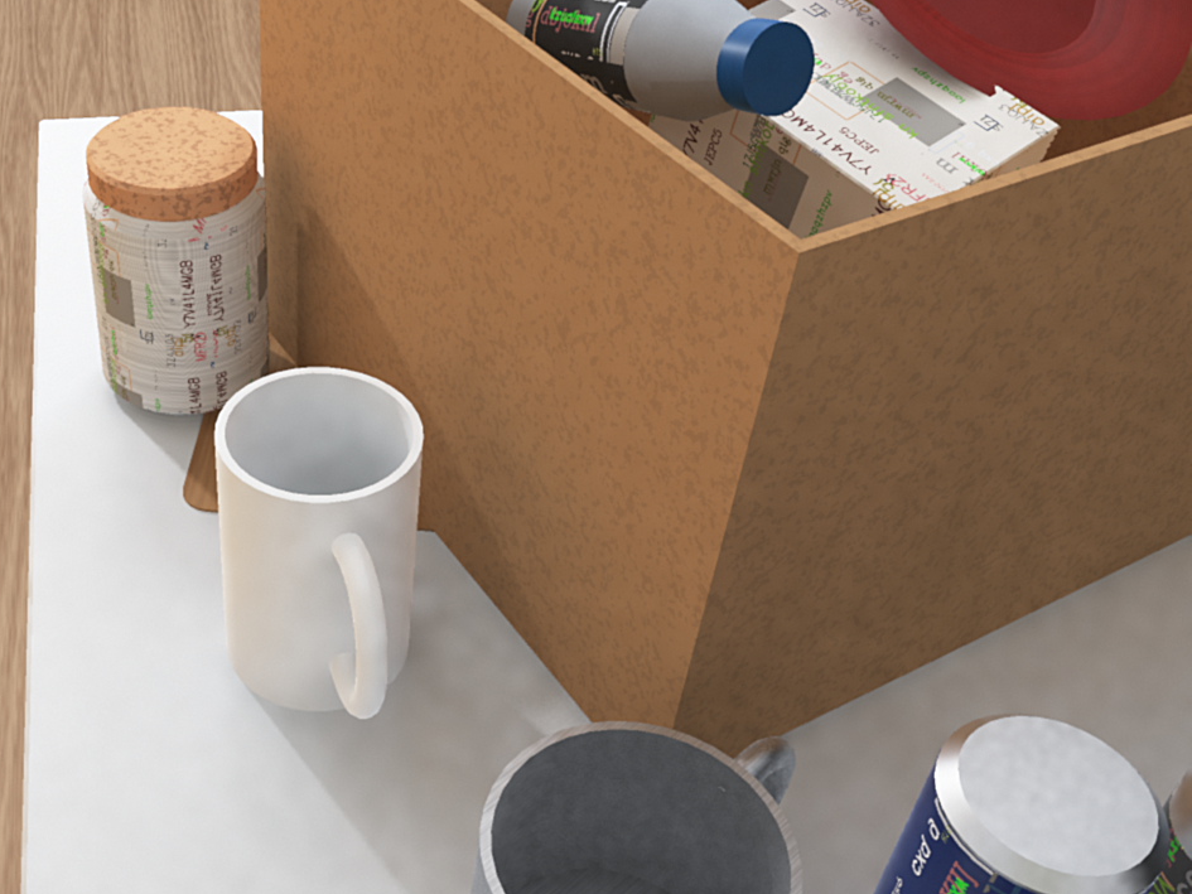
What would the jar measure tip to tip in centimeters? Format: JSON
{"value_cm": 12.8}
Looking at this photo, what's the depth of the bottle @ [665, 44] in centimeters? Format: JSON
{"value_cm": 49.2}
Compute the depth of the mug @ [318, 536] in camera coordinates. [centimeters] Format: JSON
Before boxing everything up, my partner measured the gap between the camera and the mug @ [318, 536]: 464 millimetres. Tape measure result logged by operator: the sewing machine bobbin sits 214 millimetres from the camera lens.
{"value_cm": 46.4}
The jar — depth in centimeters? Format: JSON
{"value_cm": 57.8}
